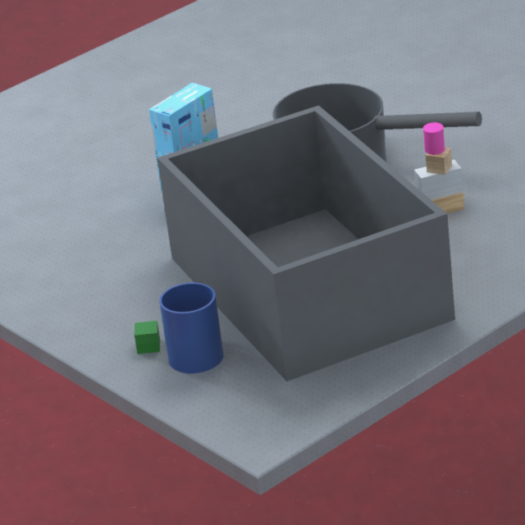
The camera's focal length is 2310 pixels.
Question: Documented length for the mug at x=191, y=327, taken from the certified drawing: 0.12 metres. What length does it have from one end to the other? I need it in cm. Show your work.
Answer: Actual span ≈ 12.0 cm (from the question)
So the length is 12.0 cm.
